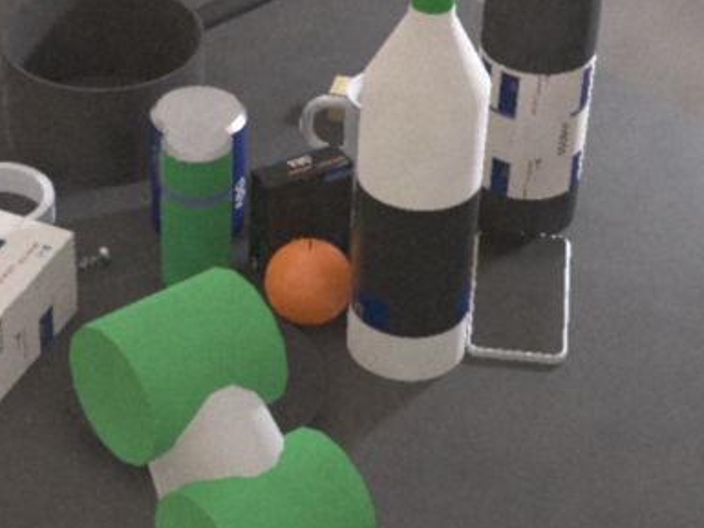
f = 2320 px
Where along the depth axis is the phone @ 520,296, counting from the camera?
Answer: 1.79 m.
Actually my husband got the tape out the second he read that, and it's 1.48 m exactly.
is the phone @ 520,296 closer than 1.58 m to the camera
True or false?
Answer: True.
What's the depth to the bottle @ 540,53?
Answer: 1.45 m.
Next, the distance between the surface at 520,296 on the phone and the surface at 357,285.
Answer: 0.13 m.
